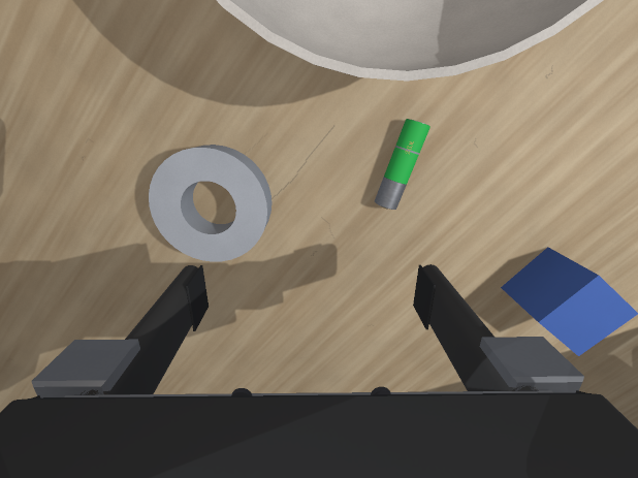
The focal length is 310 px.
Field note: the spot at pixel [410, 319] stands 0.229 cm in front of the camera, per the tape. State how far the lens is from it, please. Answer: About 0.229 m, going by the photo. Is 0.229 cm a typo?
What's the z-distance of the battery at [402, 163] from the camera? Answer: about 0.174 m
